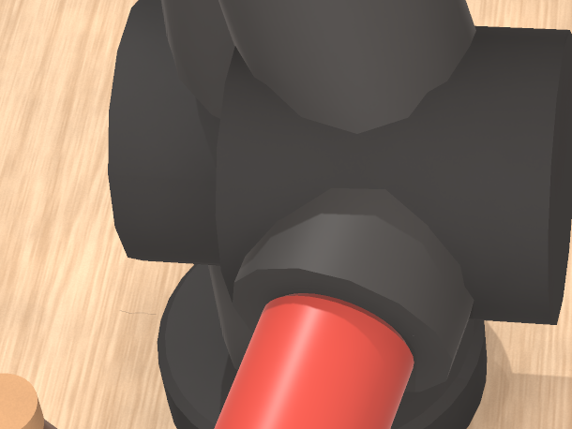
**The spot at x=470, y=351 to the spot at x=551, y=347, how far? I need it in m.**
Around 0.056 meters, point to point.

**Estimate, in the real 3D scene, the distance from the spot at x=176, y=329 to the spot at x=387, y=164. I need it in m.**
About 0.231 meters, straight-line.

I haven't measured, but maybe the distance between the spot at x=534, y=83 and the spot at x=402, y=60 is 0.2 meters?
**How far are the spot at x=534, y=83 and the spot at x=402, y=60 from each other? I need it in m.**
The distance is about 0.046 meters.

